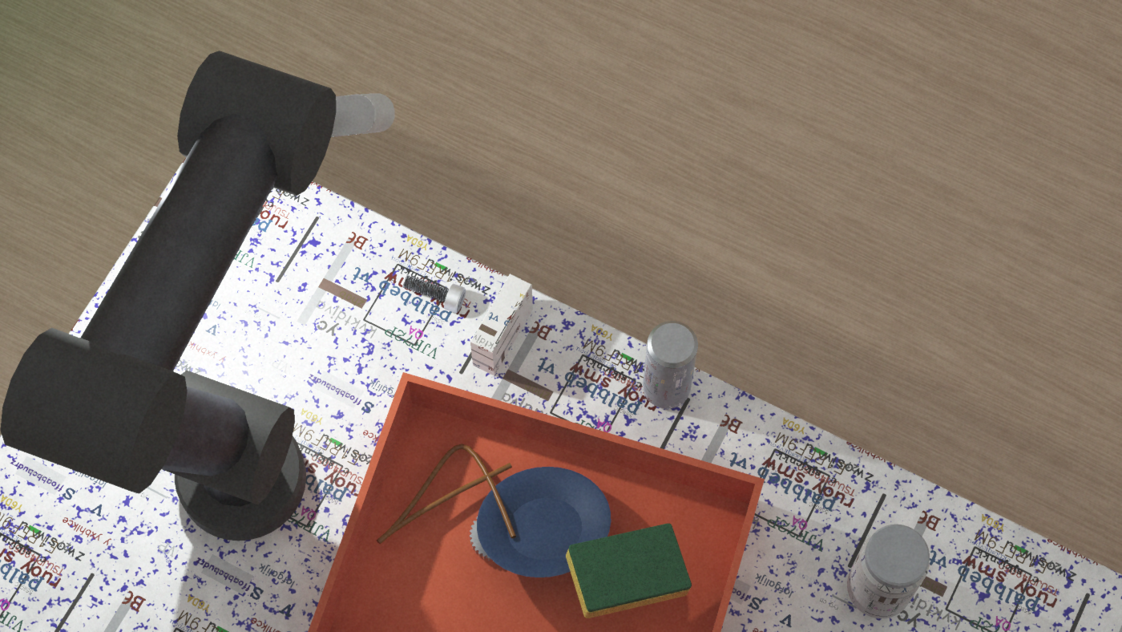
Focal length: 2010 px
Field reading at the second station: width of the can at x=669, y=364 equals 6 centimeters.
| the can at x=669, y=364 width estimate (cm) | 6 |
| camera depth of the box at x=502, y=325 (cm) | 260 |
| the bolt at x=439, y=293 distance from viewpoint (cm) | 268 |
